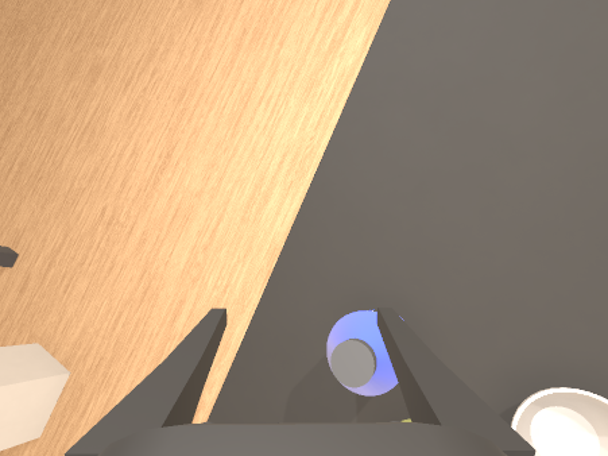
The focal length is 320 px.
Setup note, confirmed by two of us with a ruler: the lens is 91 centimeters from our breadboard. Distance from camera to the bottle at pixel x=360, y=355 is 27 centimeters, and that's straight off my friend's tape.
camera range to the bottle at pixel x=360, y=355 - 27 centimeters.
